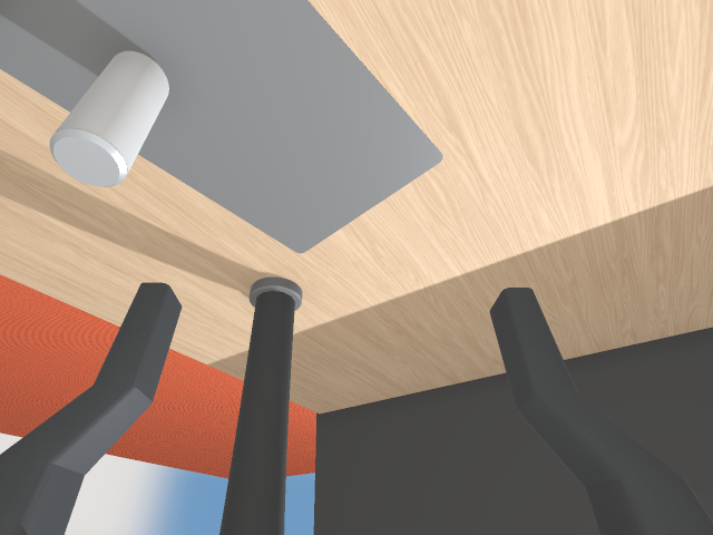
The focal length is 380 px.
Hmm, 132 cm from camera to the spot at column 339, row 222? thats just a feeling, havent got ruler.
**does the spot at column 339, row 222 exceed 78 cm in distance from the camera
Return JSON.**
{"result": false}

